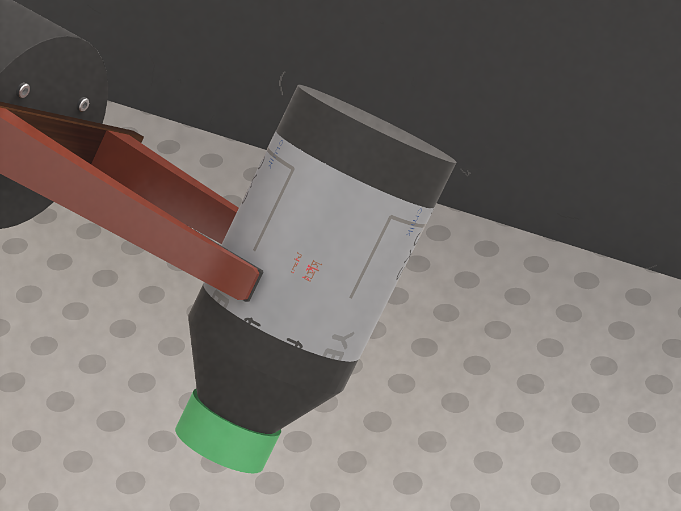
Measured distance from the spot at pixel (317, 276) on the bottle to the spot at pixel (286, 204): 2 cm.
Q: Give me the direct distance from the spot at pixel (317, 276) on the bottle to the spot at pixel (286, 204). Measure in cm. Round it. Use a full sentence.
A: The segment joining the spot at pixel (317, 276) on the bottle and the spot at pixel (286, 204) has a length of 2 cm.
